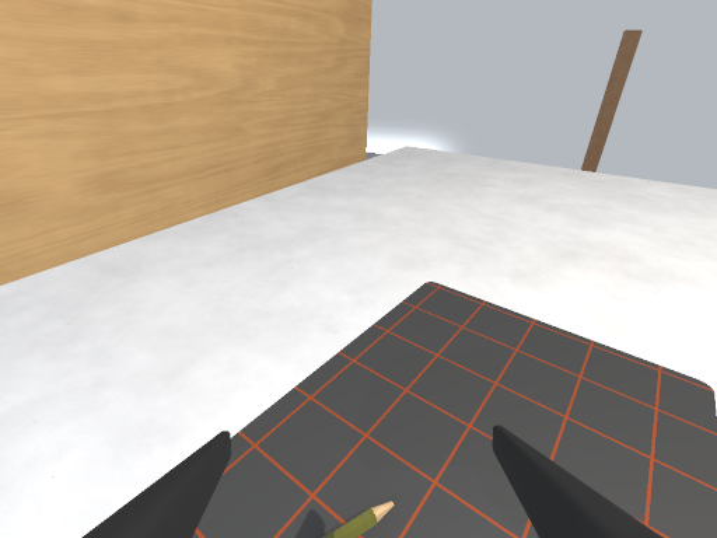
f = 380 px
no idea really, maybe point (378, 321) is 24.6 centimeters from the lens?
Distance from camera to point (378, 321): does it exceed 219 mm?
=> yes
